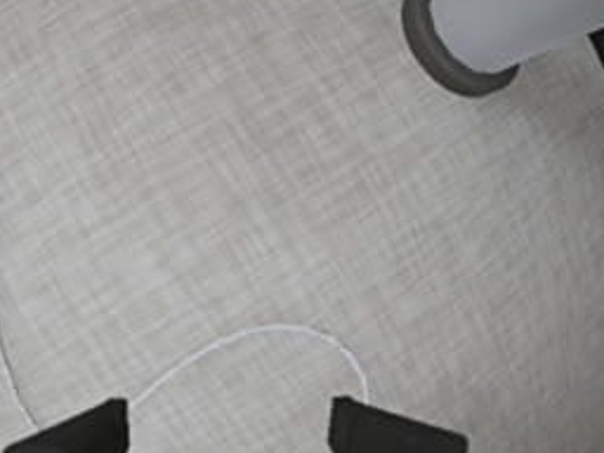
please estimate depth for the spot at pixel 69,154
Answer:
~0.198 m
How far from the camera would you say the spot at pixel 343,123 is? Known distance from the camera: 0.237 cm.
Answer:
Roughly 0.237 m. The 0.237 cm figure must have the wrong number or unit.
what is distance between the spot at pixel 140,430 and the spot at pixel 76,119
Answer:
~0.183 m
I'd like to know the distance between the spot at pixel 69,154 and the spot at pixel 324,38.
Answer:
~0.162 m
